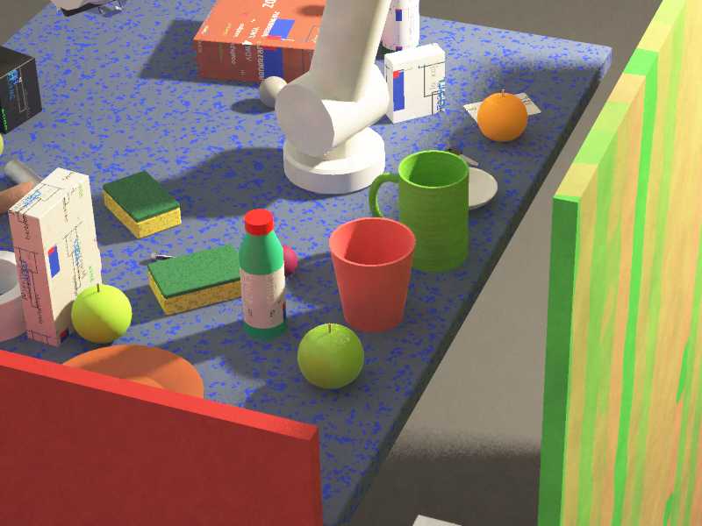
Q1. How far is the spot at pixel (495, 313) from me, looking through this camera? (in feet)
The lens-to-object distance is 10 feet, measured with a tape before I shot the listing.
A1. 10 feet

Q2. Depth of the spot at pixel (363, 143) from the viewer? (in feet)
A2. Around 7.1 feet

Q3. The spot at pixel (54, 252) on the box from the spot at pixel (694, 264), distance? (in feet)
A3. Around 2.3 feet

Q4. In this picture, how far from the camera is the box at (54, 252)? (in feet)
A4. Around 6.1 feet

